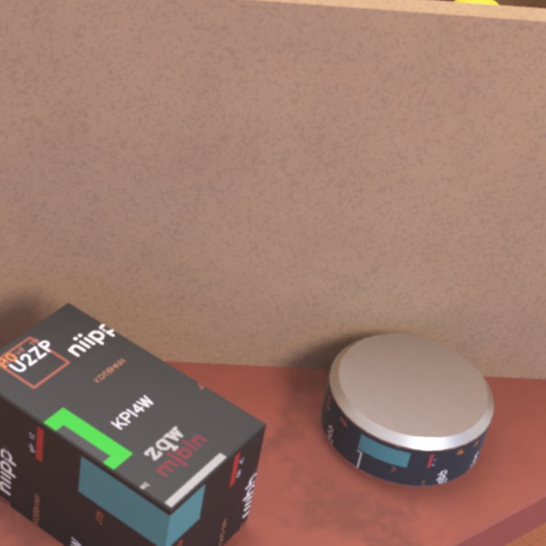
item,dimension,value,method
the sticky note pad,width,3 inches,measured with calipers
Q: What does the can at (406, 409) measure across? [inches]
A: around 3.2 inches
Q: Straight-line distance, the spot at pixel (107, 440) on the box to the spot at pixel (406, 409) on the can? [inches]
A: around 6.6 inches
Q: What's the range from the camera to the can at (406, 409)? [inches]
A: around 26.1 inches
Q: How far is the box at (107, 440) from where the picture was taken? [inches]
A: around 22.8 inches
